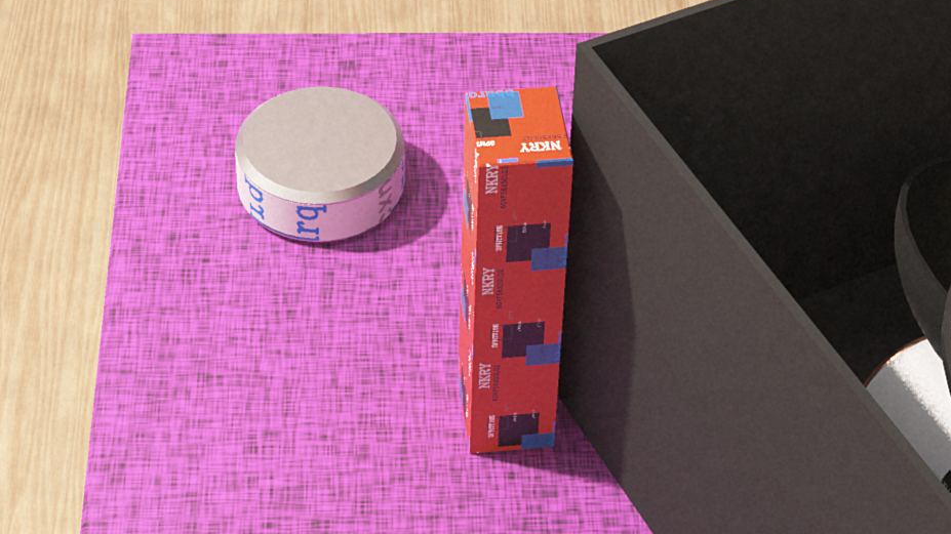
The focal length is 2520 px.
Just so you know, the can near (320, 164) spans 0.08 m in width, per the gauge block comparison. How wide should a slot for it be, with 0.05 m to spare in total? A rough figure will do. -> 0.13 m
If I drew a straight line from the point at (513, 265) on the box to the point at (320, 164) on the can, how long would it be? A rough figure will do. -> 0.19 m
